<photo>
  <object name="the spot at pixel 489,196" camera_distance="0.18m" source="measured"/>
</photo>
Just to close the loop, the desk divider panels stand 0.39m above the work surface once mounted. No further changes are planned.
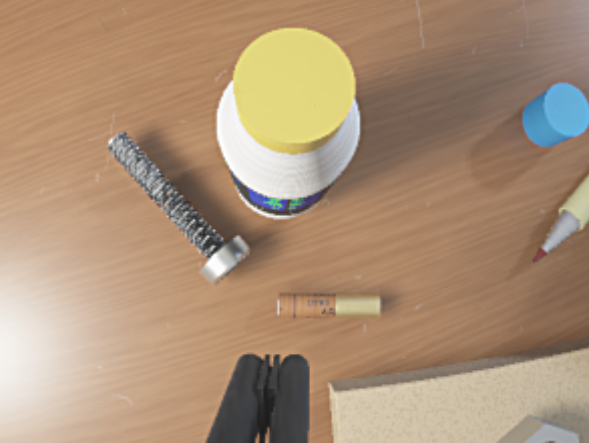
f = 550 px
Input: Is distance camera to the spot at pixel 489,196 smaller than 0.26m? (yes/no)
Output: yes
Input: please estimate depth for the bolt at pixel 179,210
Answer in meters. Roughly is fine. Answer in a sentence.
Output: It's 0.16m away.
